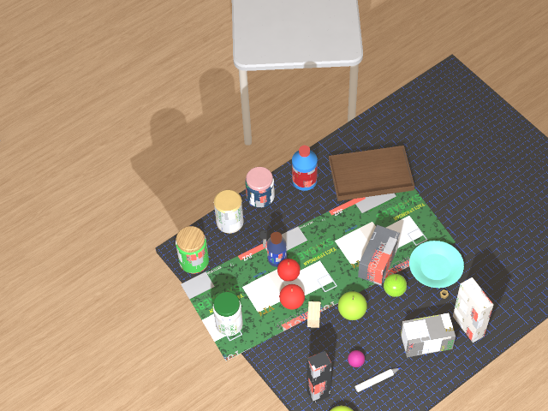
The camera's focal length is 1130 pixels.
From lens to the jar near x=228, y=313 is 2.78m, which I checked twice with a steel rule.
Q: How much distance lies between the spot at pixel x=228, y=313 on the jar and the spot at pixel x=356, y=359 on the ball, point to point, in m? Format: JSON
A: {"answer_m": 0.34}
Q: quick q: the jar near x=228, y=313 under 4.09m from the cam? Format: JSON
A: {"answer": true}
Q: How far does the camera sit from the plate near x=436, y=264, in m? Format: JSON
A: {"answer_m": 2.97}
